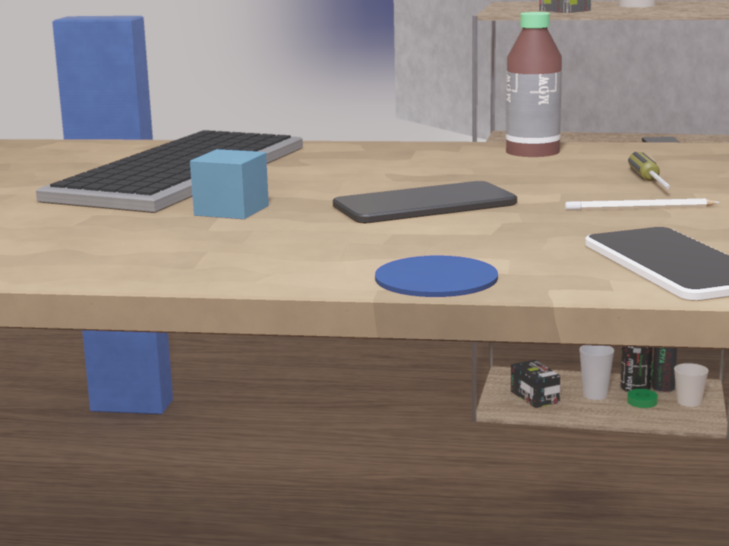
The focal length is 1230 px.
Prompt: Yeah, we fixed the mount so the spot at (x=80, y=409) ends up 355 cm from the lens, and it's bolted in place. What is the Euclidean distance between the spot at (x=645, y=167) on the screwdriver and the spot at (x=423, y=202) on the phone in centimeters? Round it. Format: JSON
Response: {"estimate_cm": 29}

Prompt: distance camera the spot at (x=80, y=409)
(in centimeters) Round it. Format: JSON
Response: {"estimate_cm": 355}

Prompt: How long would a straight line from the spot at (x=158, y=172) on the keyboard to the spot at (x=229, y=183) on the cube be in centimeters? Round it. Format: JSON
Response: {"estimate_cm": 18}

